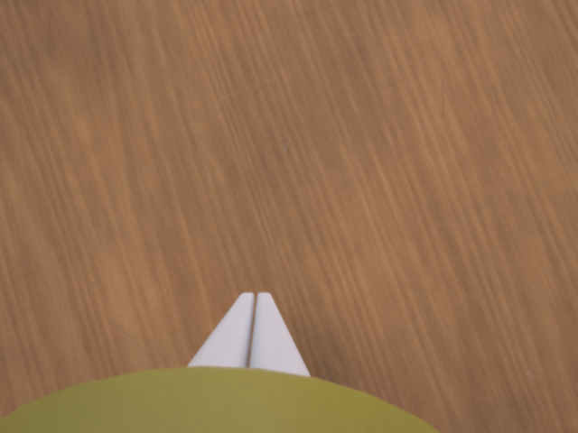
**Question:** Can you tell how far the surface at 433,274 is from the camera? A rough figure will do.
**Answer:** approximately 0.12 meters

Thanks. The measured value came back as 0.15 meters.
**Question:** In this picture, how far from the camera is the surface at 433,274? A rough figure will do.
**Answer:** 0.15 meters

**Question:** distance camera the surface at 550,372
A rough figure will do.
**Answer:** approximately 0.14 meters

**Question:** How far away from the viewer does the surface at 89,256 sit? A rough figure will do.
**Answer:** approximately 0.16 meters

